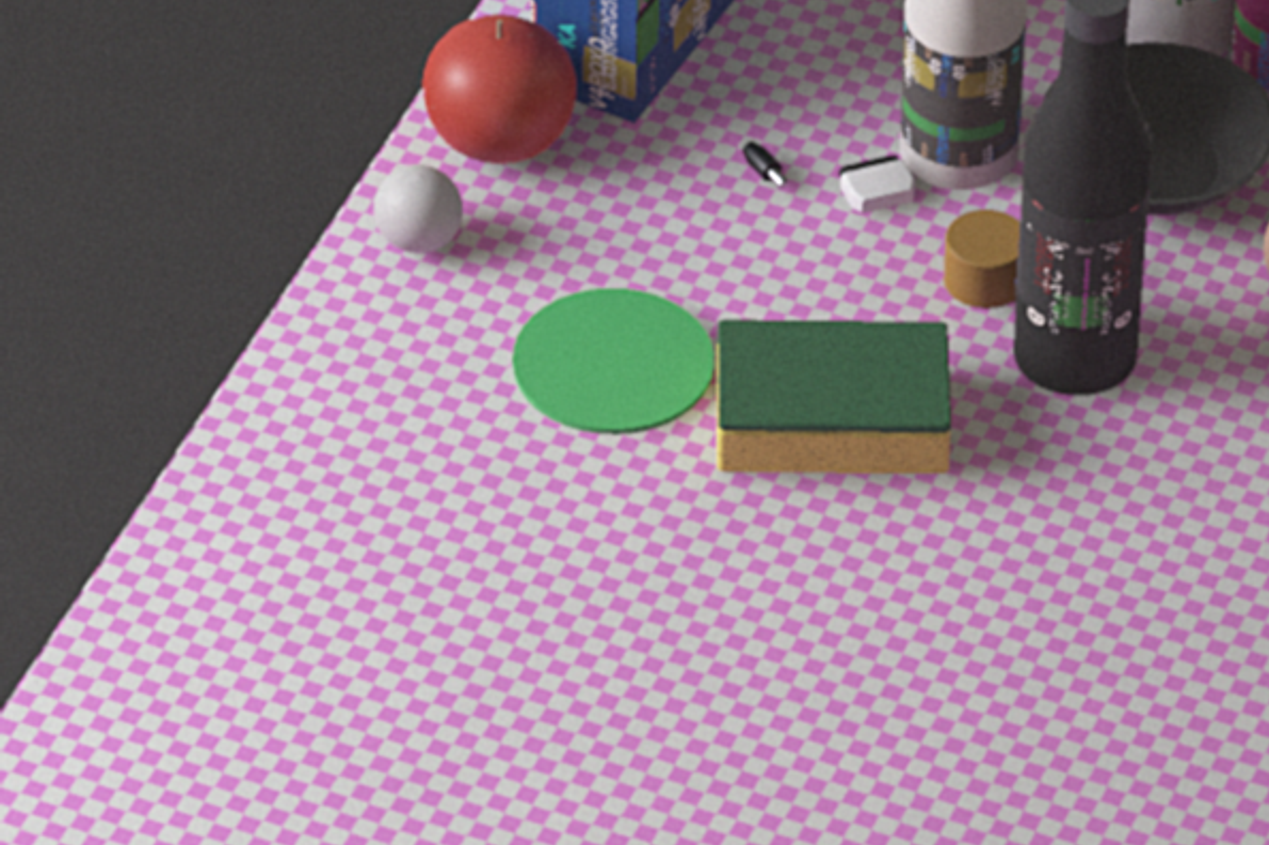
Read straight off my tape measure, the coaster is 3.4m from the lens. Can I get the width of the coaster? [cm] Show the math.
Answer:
Distance from the camera ~ 340.0 cm (as stated)
Edge pixels: (512, 361), (713, 361)
Size in the image = 713 - 512 = 201 px
Focal length ~ 8900 px
Real size = distance from the camera * size in the image / focal length = 340.0 * 201 / 8900 = 7.7 cm
